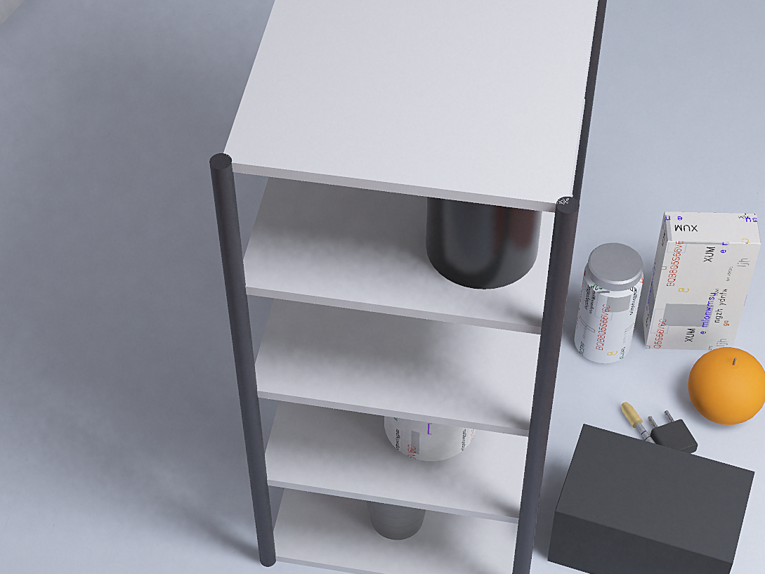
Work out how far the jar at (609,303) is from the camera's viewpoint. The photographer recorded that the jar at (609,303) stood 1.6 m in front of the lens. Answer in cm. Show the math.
Depth: about 160.0 cm, as given
Answer: 160.0 cm
